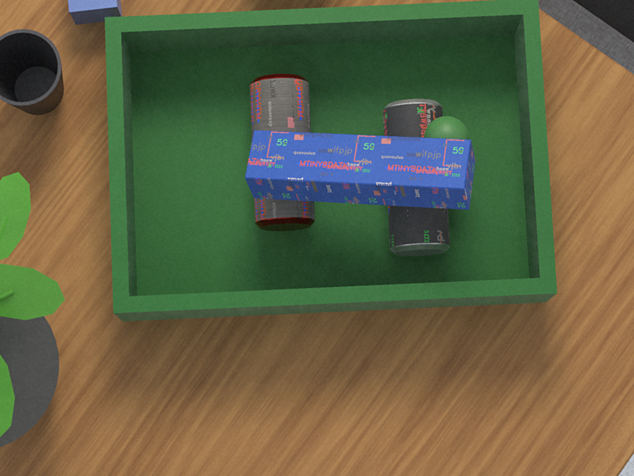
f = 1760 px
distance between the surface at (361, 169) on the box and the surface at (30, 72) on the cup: 0.34m
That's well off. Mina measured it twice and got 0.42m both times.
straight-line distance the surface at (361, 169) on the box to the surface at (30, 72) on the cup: 0.42m
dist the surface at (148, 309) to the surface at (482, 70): 0.47m
